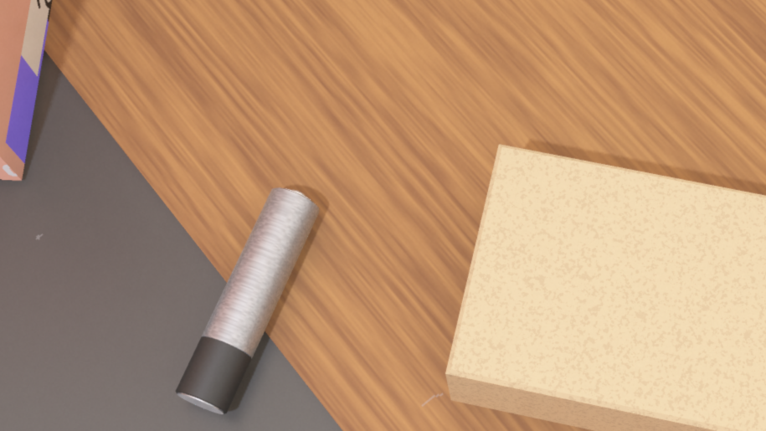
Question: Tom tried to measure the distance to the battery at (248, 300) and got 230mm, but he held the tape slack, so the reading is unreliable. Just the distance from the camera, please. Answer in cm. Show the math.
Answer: Actual size ≈ 4.5 cm
Edge pixels: (199, 406), (299, 191)
Size in pixels = sqrt((299 - 199)^2 + (406 - 191)^2) = 237 px
Focal length ≈ 1360 px
Depth = focal length * actual size / size in pixels = 1360 * 4.5 / 237 = 25.8 cm
